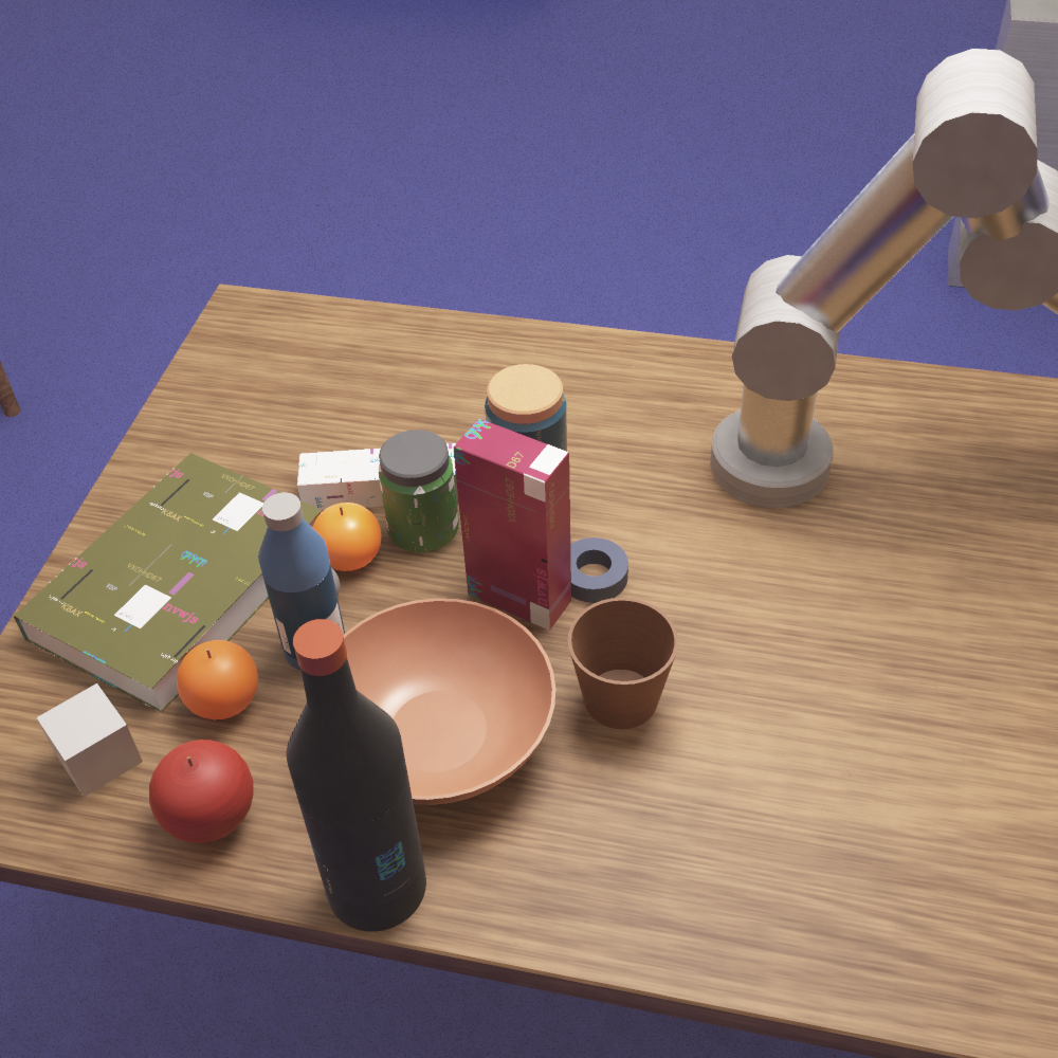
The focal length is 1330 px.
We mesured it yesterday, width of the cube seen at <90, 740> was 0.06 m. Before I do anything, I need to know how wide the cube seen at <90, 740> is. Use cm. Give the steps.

Actual span = 6.0 cm (as stated)
No estimate is needed, so the answer is 6.0 cm.
